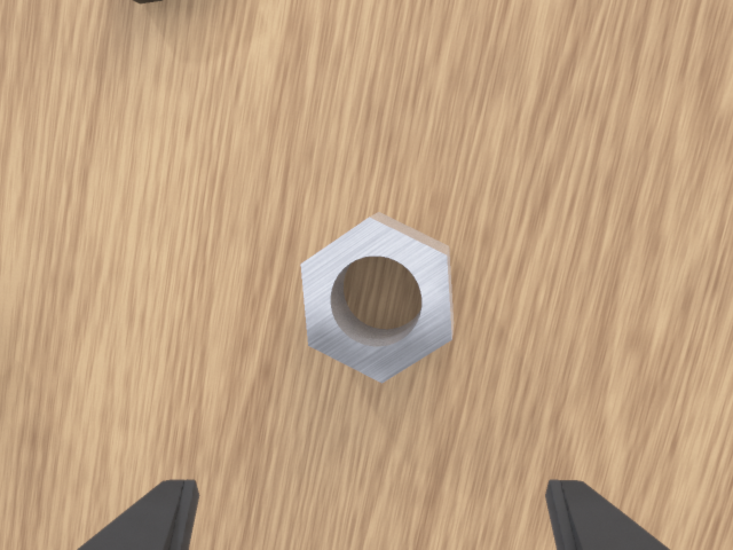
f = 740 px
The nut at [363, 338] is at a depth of 7.9 inches.
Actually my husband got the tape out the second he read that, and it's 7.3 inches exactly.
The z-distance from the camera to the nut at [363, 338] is 7.3 inches.
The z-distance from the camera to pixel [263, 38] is 7.5 inches.
